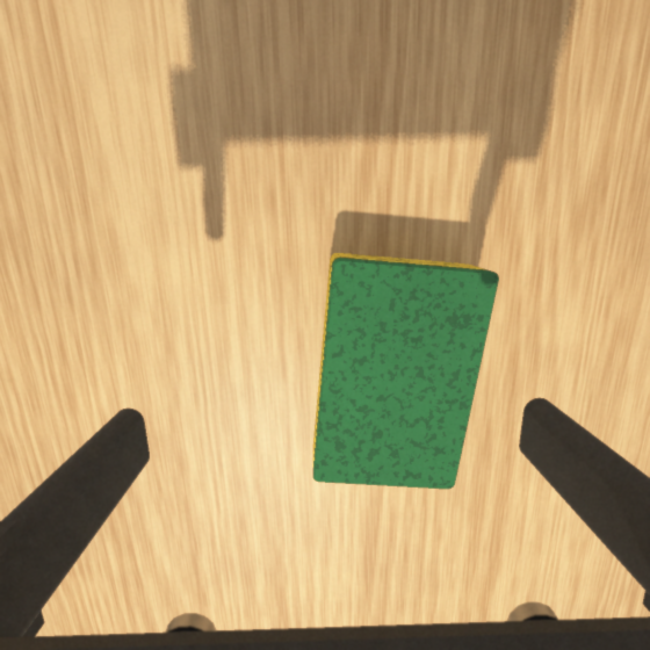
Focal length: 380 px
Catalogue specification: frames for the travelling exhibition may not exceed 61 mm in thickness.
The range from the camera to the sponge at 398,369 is 162 mm.
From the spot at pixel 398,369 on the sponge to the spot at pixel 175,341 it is 109 mm.
